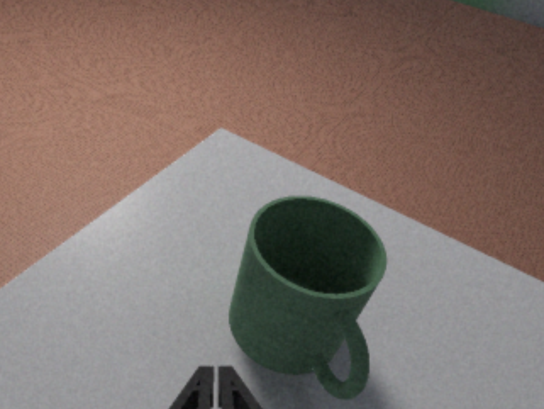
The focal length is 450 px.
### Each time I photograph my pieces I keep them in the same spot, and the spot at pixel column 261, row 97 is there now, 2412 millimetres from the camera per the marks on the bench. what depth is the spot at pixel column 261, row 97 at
2412 millimetres

